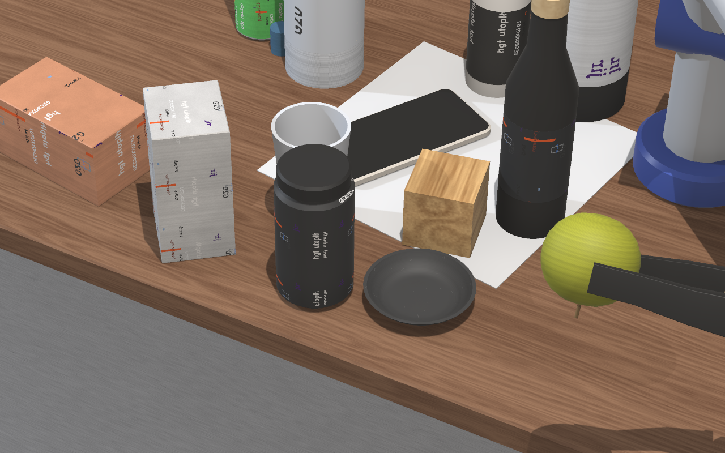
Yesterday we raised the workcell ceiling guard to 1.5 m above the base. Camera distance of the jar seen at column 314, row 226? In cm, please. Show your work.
True span ≈ 13.6 cm
Edge pixels: (314, 144), (314, 308)
Span in pixels = 308 - 144 = 164 px
Focal length ≈ 1750 px
Depth = focal length × true span / span in pixels = 1750 × 13.6 / 164 = 145.1 cm
